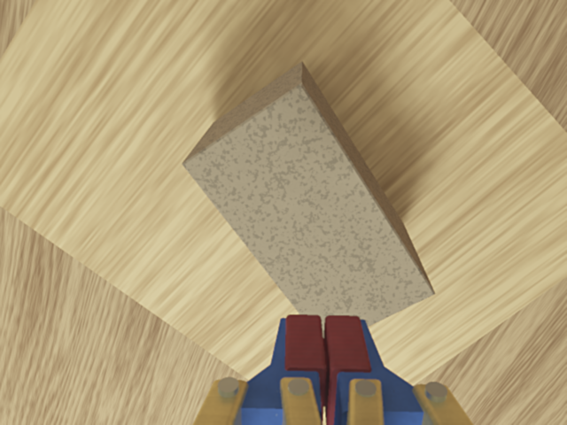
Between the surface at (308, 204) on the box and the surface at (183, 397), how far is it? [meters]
0.22 m.

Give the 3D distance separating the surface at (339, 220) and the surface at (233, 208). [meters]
0.045 m.

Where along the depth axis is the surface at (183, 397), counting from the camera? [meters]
0.338 m.

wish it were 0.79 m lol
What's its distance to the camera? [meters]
0.338 m.

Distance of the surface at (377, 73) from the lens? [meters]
0.238 m.

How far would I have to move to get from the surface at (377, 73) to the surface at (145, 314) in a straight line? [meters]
0.211 m.

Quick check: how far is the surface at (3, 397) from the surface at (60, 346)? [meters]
0.074 m.

